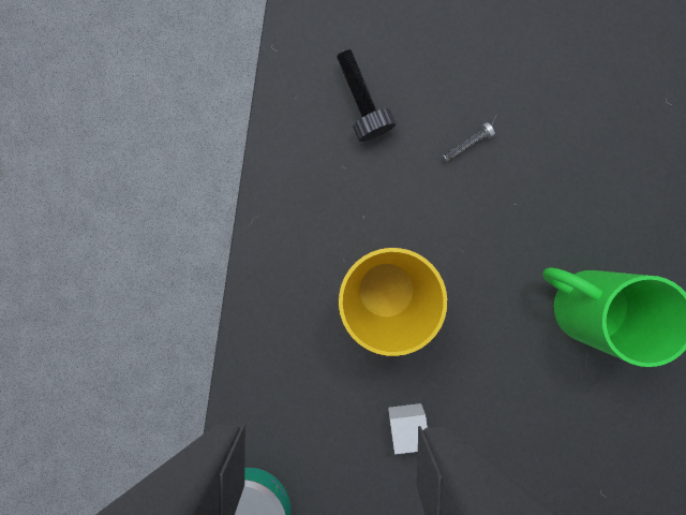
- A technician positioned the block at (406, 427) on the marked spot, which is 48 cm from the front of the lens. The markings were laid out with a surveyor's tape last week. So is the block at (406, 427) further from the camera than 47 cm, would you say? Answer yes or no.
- yes
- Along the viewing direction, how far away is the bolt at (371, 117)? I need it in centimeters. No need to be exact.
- 47 cm
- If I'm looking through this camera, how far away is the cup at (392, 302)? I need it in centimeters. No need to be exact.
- 51 cm
